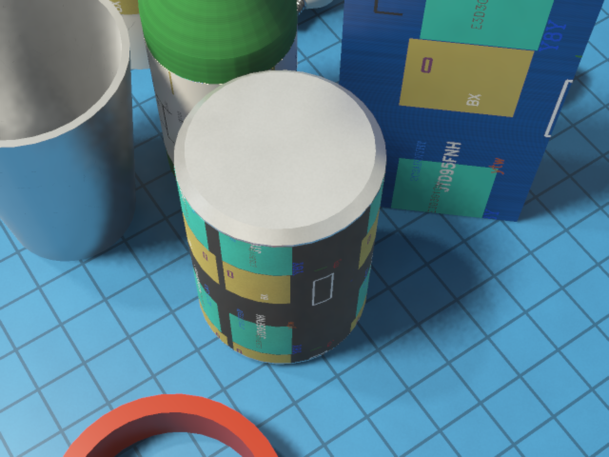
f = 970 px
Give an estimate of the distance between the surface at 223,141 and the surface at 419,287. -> approximately 136 mm
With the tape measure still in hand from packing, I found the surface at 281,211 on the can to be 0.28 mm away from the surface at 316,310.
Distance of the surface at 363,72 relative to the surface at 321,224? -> approximately 78 mm
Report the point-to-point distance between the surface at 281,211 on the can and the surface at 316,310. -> About 61 mm, going by the photo. Is 0.28 mm a typo?
